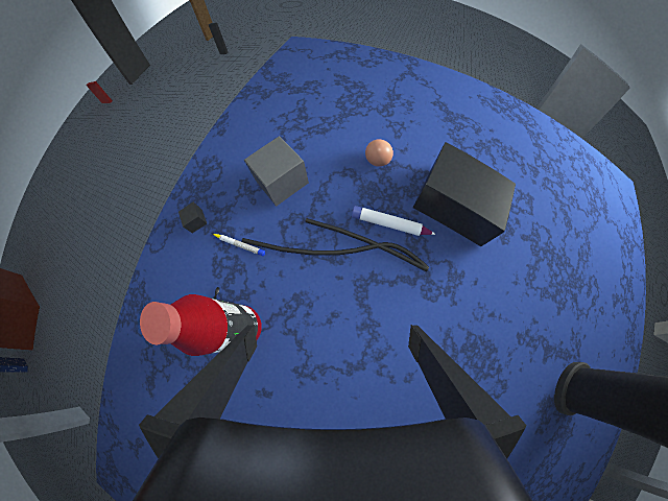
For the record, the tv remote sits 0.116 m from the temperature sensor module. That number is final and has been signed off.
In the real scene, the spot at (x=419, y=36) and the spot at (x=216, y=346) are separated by 2.945 m, point to point.
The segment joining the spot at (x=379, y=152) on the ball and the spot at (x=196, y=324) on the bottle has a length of 0.296 m.
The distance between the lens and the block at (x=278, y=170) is 0.303 m.
